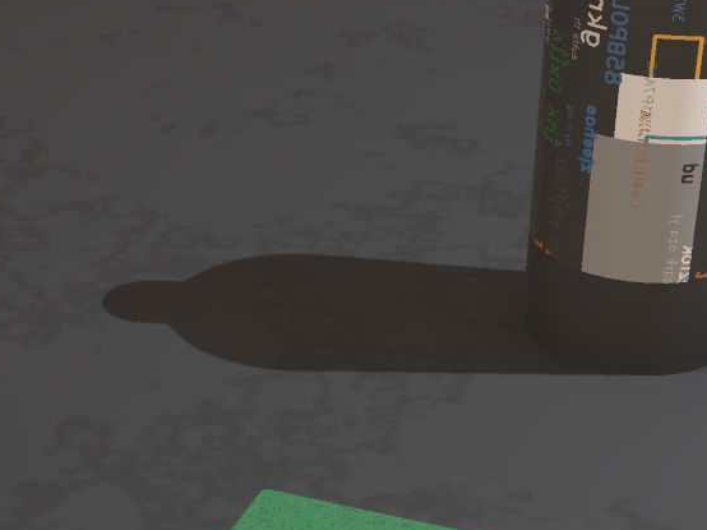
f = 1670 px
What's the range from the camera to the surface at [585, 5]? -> Roughly 0.601 m.
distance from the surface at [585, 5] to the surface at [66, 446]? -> Roughly 0.242 m.
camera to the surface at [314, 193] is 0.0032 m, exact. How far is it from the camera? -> It looks closer to 0.805 m, so I'd double-check that 0.0032 m.
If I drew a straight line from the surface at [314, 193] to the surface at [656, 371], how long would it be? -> Roughly 0.223 m.
